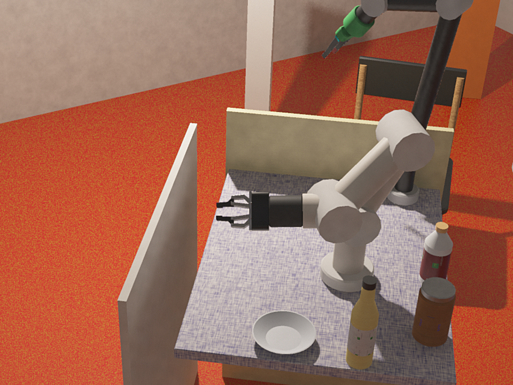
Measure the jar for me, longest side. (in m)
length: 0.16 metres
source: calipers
The overall length of the jar works out to 0.16 metres.
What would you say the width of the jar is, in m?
The jar has a width of 0.08 metres.
